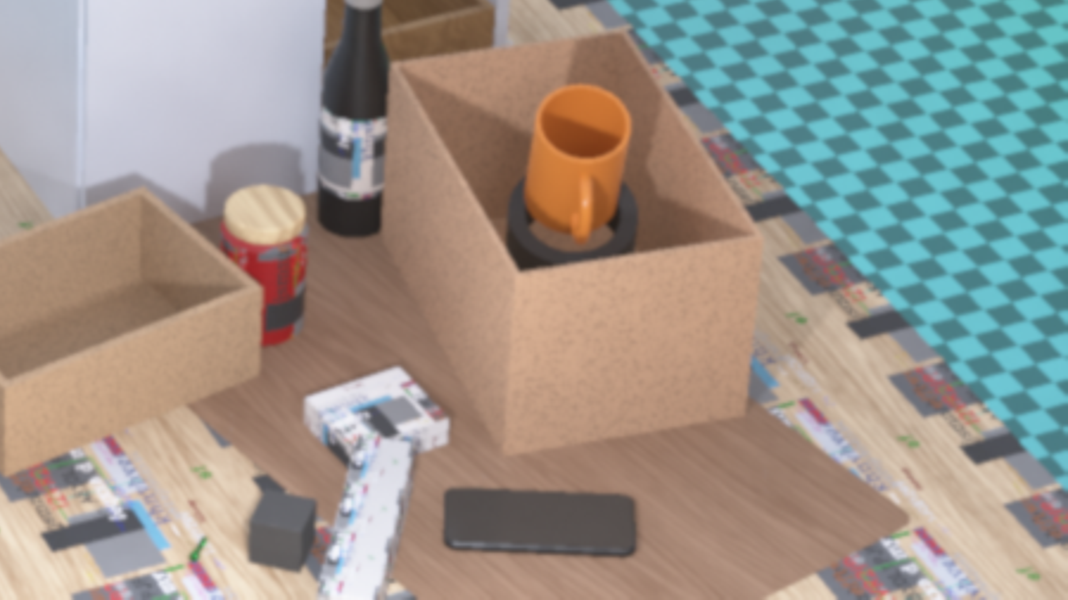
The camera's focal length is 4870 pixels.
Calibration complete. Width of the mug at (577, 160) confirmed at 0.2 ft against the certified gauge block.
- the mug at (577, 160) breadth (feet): 0.2
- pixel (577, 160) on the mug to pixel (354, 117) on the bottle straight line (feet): 0.7
